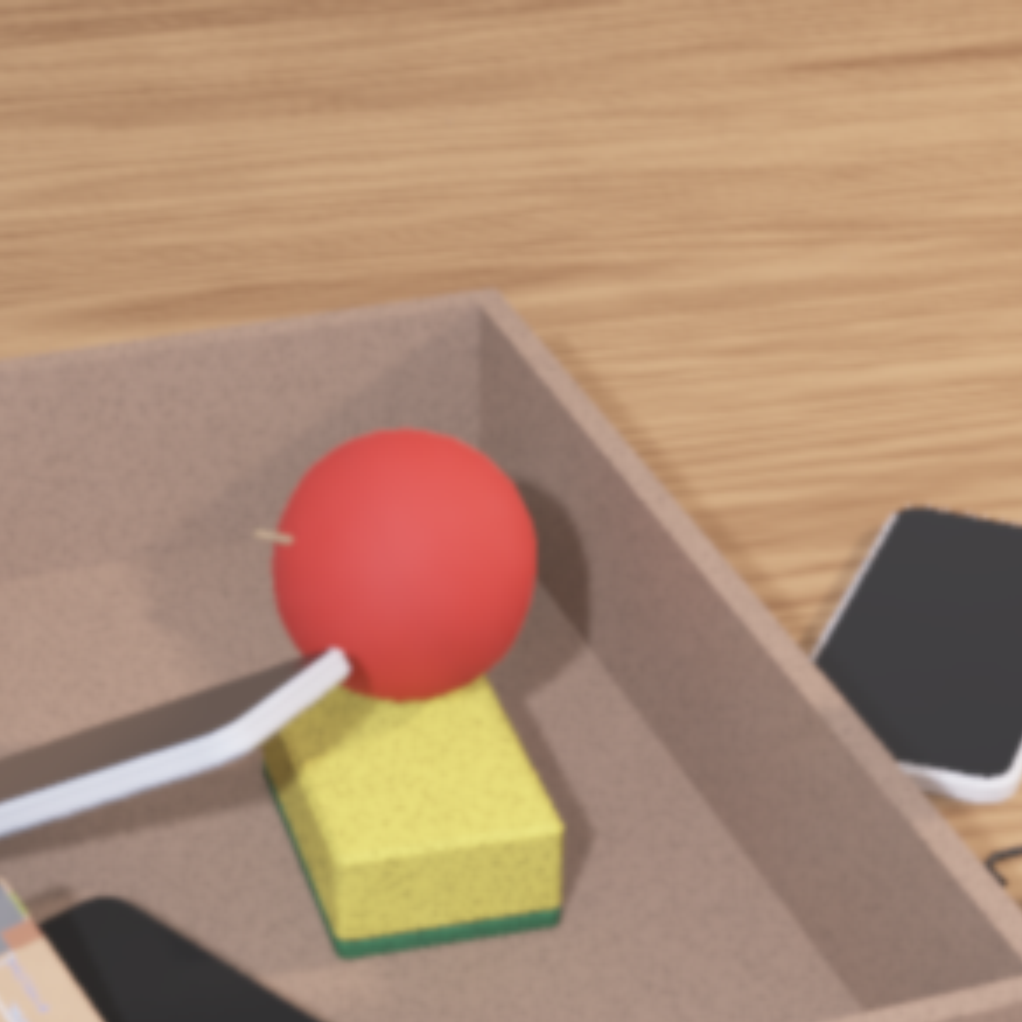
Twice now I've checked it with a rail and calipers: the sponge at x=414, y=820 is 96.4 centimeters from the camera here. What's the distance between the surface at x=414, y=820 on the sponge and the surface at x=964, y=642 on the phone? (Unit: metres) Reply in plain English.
It comes to 0.223 m.
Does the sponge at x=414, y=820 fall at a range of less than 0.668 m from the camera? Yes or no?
No.
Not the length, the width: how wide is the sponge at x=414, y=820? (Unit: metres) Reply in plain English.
0.072 m
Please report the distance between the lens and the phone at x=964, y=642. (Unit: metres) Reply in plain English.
1.113 m from the camera.
